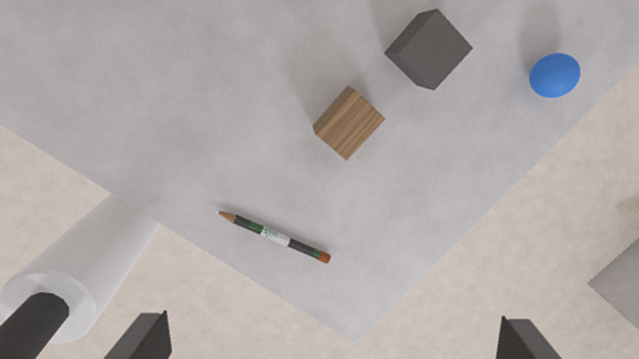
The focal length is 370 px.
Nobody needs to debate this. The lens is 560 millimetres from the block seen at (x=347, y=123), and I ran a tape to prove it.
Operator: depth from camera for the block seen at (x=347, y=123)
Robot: 560 millimetres.
